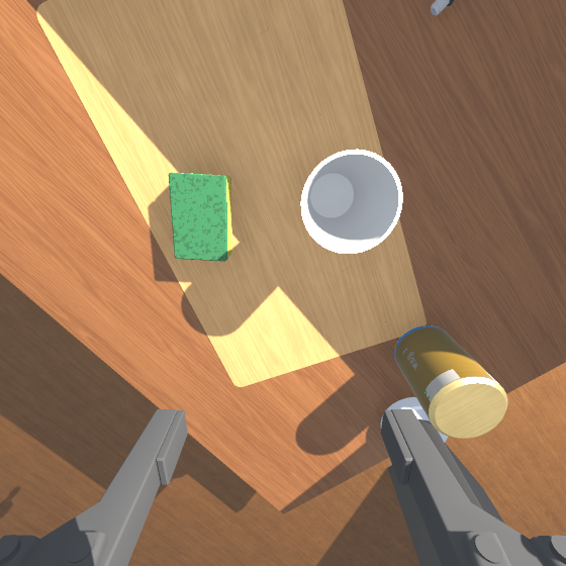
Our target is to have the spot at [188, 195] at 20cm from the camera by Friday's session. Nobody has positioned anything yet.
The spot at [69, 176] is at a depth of 32.5cm.
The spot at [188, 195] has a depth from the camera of 29.9cm.
